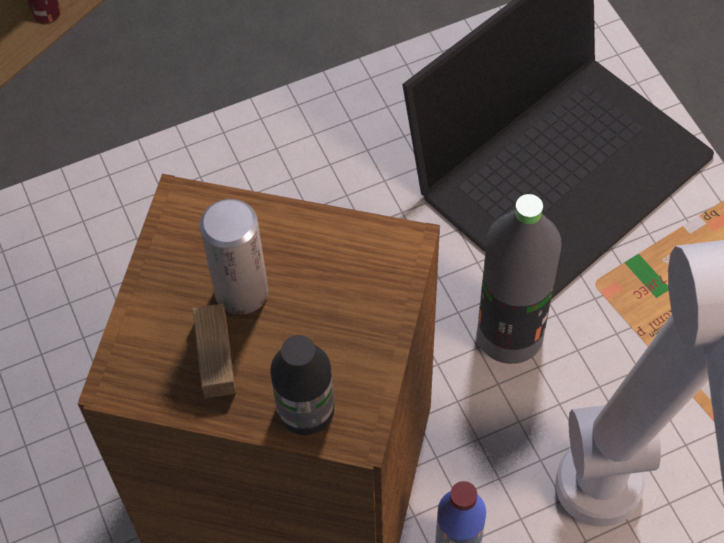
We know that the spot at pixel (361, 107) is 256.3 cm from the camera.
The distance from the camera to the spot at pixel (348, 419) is 165.5 cm.
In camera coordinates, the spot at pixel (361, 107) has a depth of 256.3 cm.
